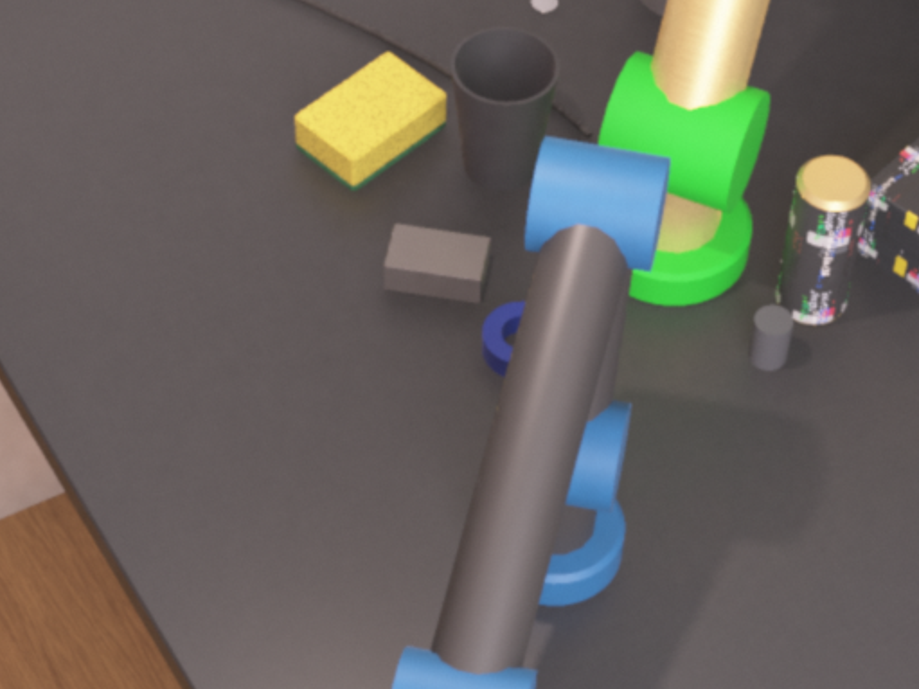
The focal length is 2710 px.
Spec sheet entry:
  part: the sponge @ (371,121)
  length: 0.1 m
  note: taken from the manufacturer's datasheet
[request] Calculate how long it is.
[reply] 0.1 m.
